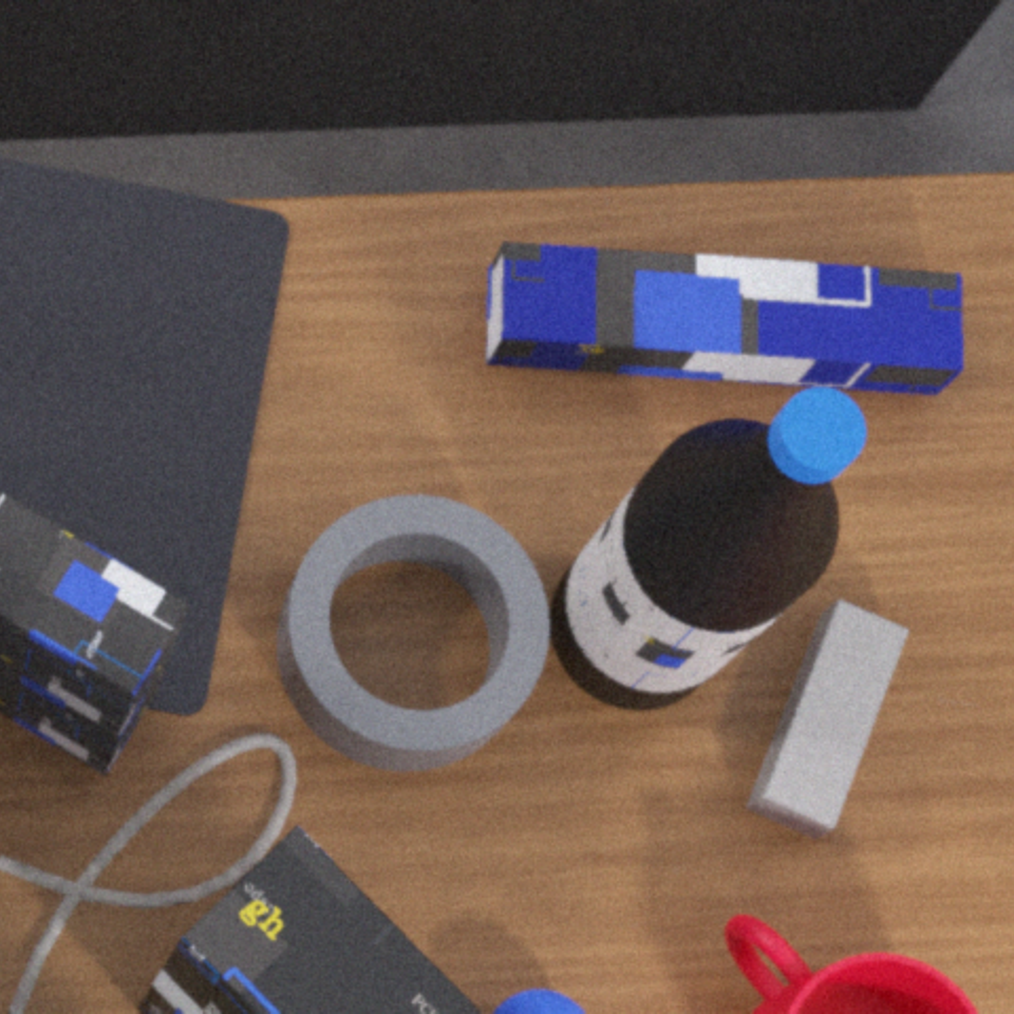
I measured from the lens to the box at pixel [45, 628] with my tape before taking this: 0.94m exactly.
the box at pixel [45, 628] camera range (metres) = 0.94
